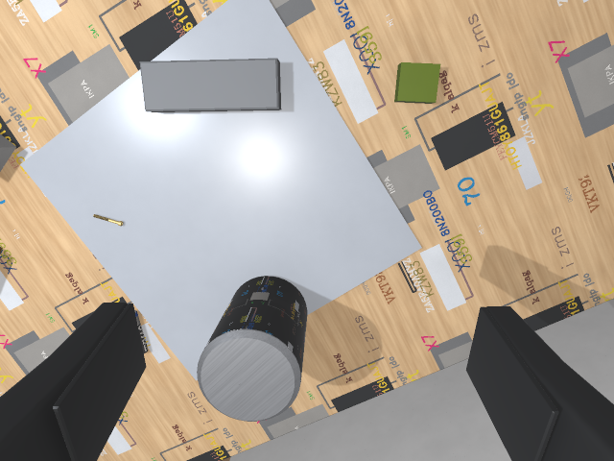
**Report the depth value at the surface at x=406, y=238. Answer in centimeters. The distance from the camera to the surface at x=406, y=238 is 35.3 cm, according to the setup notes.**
35.3 cm

